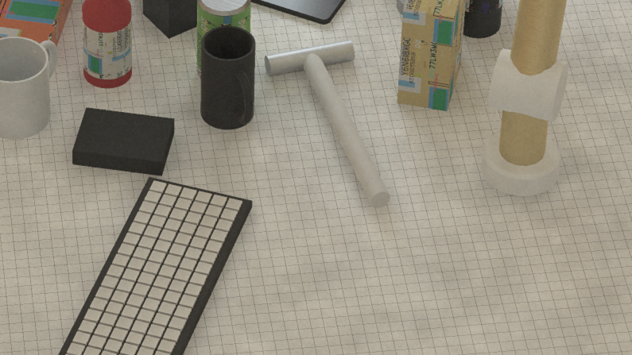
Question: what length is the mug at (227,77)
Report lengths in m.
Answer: 0.13m end to end.

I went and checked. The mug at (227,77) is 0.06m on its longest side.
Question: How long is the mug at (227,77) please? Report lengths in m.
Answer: I'll go with the given 0.06m.

